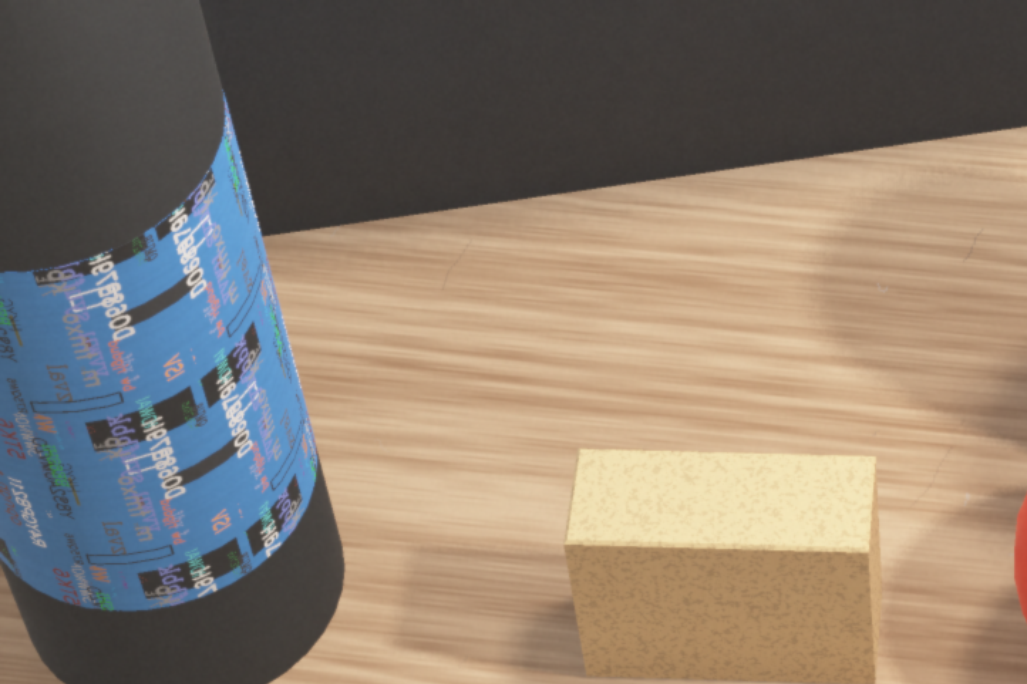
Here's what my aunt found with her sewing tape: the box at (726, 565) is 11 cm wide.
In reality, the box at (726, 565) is 11 cm wide.
